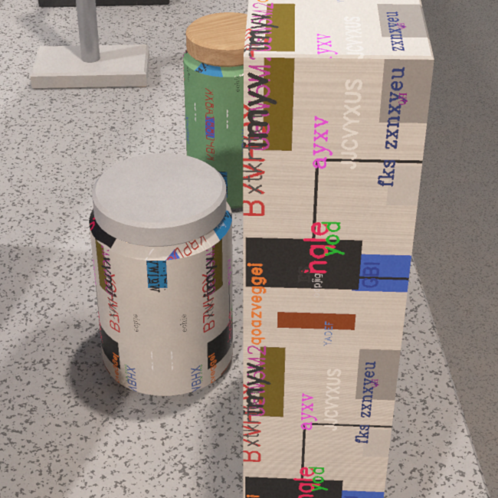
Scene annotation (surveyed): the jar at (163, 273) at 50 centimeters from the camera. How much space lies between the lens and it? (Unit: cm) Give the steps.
Depth = 50.0 cm (from the question)
So the depth is 50.0 cm.
